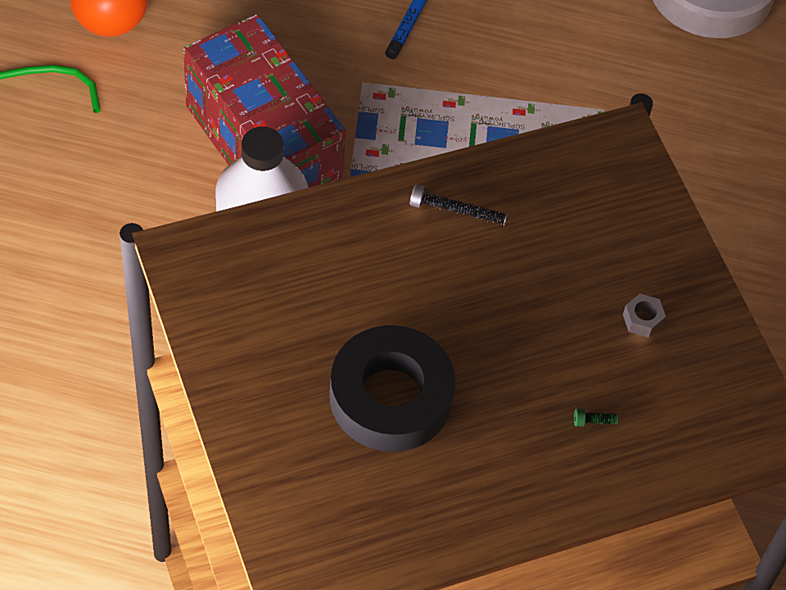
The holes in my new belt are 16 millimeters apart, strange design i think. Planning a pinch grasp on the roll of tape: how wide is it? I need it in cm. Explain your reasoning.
Distance ≈ 98.5 cm
Opposite edges: (330, 388), (454, 388)
Size in the image = 454 - 330 = 124 px
Focal length ≈ 1920 px
True size = distance * size in the image / focal length = 98.5 * 124 / 1920 = 6.4 cm
